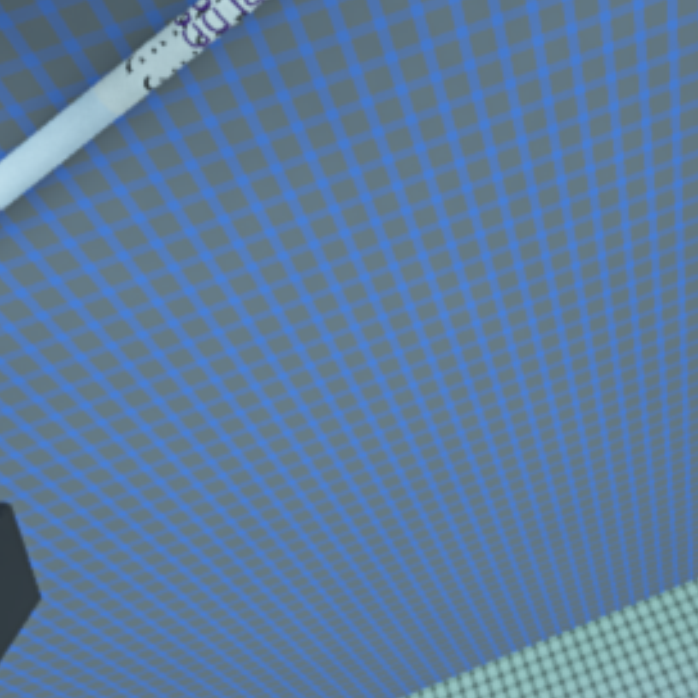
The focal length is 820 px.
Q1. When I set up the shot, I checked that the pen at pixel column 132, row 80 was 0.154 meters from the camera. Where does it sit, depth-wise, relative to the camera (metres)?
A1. 0.154 meters

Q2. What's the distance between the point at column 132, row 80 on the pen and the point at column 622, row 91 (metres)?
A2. Around 0.106 meters

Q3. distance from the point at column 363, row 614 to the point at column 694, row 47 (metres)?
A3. Around 0.248 meters

